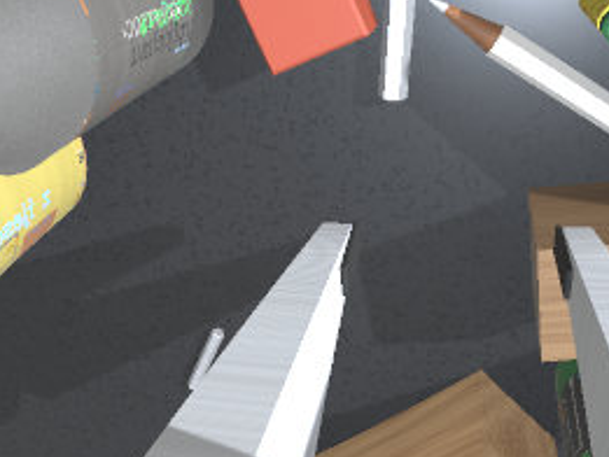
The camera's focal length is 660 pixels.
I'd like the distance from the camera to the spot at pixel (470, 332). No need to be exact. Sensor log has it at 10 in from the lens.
10 in from the camera.
